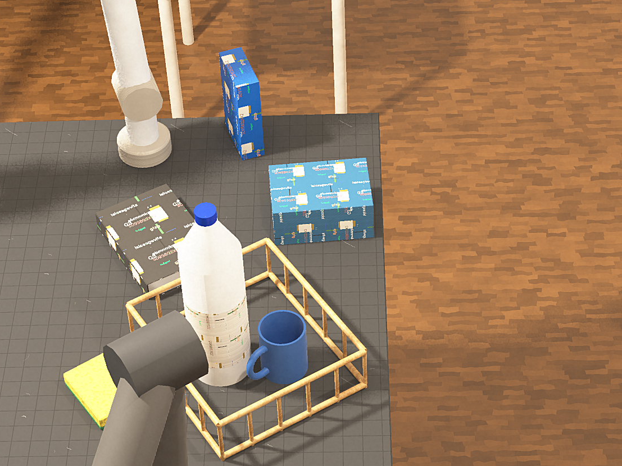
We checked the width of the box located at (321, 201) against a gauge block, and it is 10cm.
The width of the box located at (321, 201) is 10cm.
